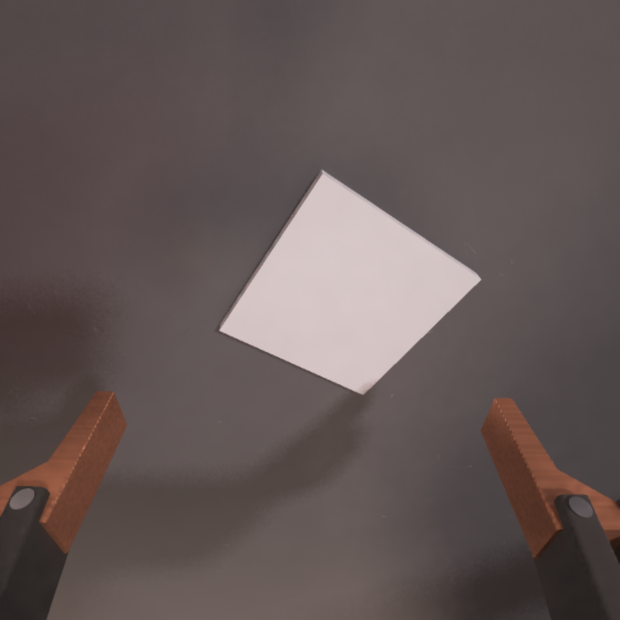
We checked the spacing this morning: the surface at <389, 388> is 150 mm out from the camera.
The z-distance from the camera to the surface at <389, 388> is 150 mm.
